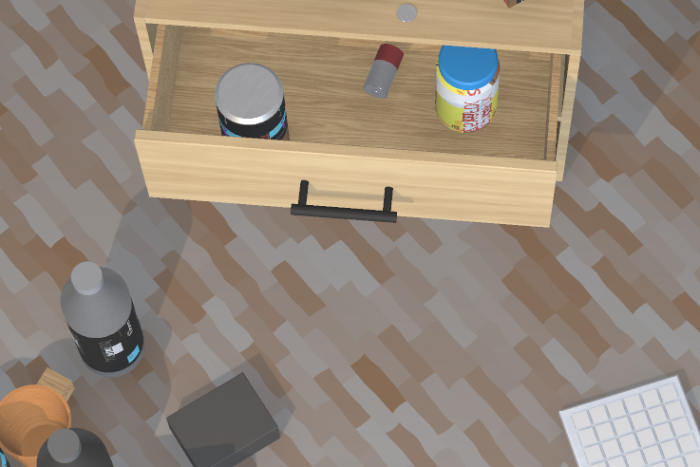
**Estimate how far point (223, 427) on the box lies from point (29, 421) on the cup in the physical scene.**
Around 0.2 m.

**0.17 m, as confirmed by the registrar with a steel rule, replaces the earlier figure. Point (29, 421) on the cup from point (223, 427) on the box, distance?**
0.17 m.

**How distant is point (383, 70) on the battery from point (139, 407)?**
Around 0.37 m.

